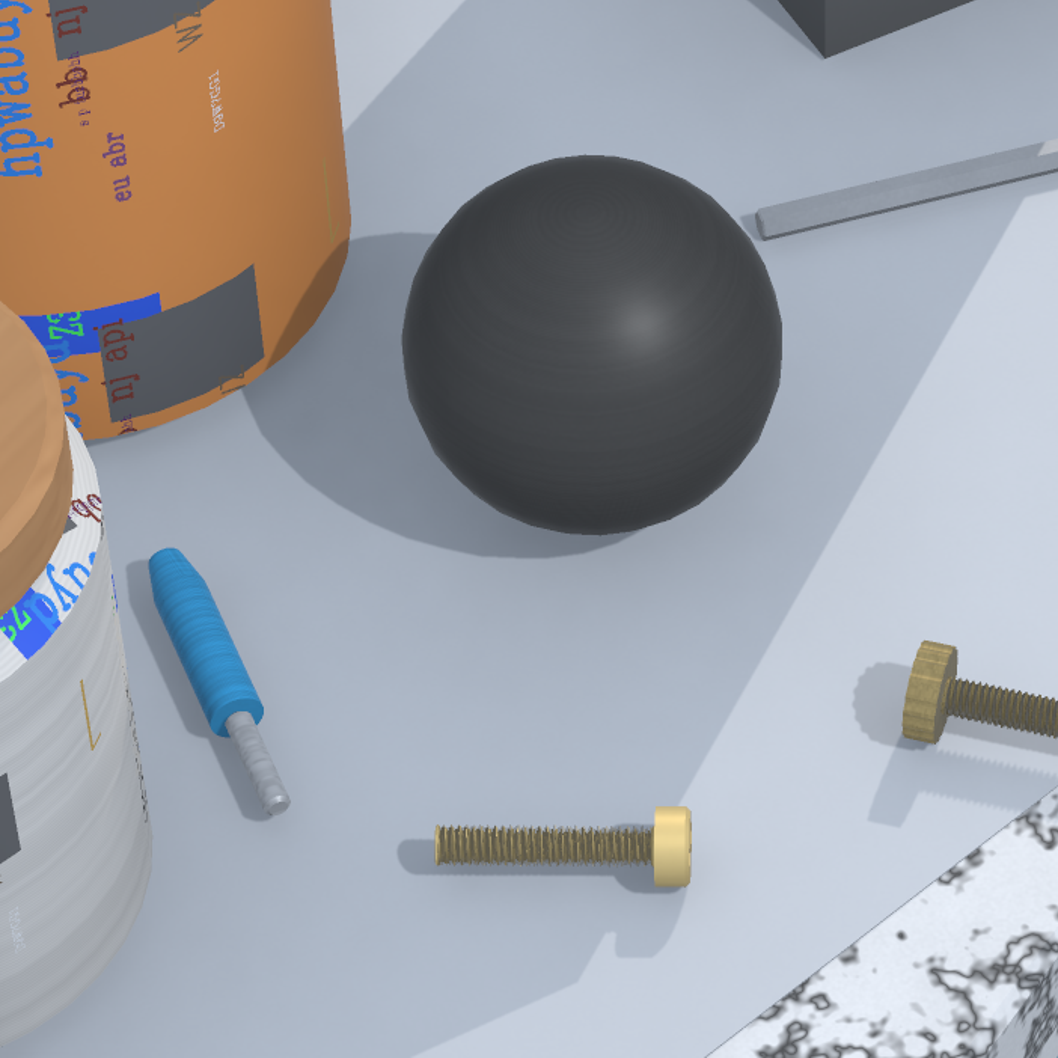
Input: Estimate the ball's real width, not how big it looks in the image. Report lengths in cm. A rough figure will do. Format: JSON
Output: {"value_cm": 5}
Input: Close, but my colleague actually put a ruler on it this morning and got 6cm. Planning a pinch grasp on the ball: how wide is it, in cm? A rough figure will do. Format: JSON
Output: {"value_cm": 6}
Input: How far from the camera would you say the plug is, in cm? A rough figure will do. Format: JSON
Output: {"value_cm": 85}
